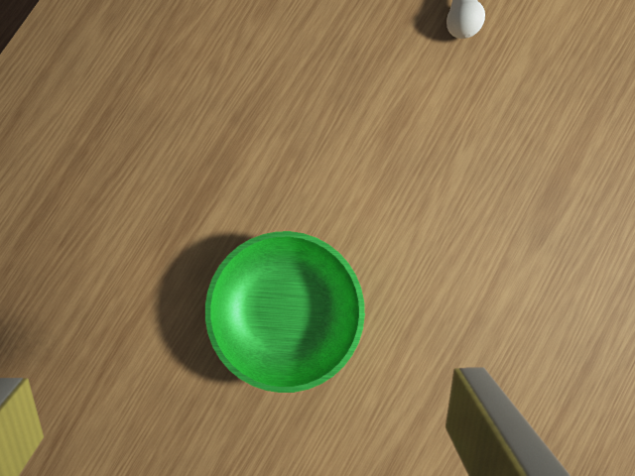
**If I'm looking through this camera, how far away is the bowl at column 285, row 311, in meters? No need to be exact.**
0.25

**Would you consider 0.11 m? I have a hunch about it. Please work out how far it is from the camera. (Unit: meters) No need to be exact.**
0.25

